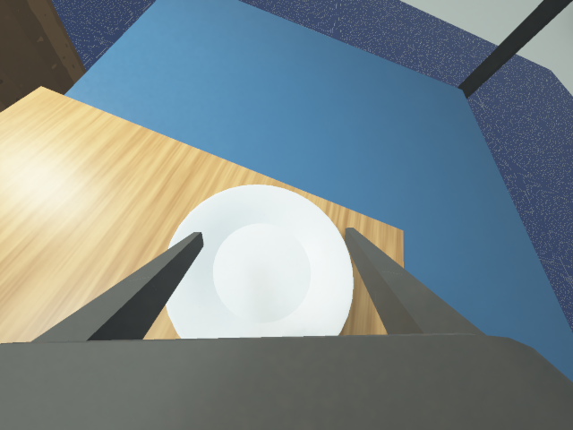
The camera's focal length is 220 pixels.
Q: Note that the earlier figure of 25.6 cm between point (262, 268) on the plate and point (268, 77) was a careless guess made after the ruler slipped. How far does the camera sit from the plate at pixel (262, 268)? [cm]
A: 20.2 cm
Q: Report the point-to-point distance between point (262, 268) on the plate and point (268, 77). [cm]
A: 29.1 cm
